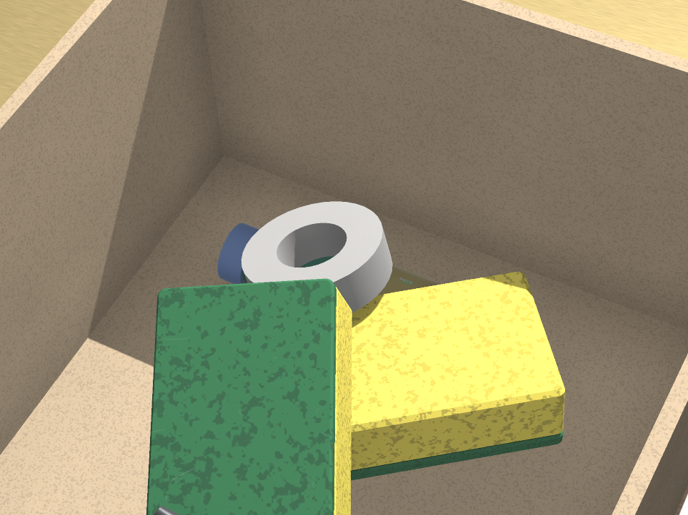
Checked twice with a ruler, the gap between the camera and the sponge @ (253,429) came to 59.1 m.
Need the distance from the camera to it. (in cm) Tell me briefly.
Roughly 59.1cm. The 59.1 m figure must have the wrong number or unit.
